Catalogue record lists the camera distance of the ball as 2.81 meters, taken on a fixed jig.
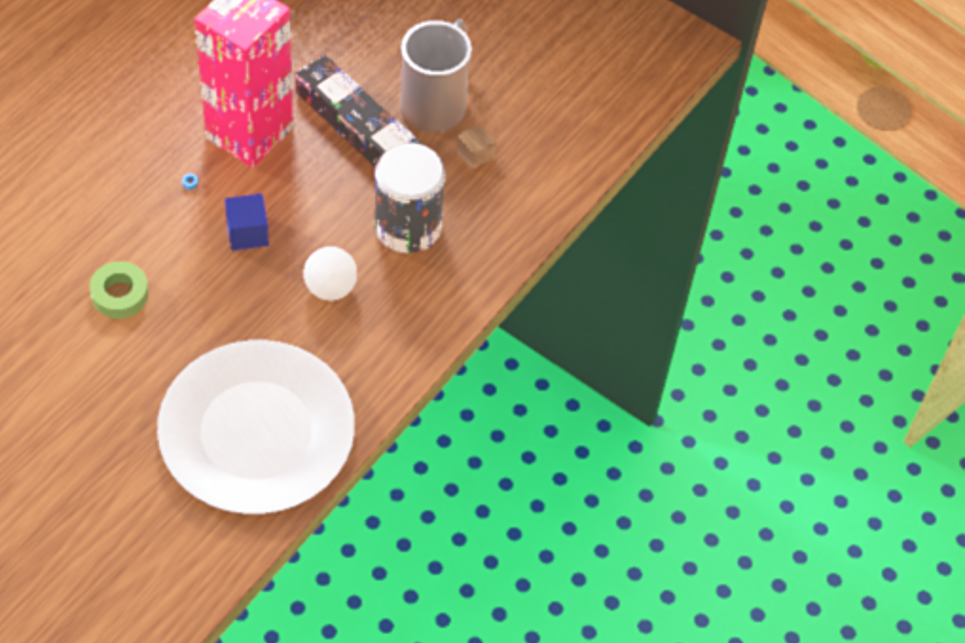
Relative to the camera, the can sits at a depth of 2.8 meters.
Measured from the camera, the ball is 2.81 meters away.
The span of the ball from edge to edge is 0.07 meters.
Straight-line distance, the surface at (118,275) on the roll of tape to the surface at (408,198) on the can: 0.44 meters.
